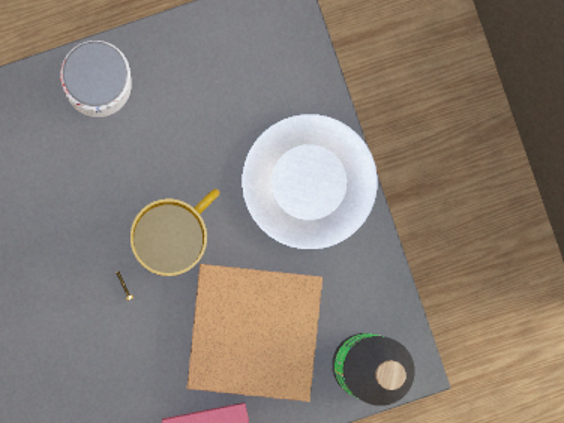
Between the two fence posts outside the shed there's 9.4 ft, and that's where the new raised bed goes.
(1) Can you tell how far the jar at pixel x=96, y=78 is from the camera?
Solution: 8 ft
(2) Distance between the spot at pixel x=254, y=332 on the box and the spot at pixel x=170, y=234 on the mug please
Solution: 0.5 ft
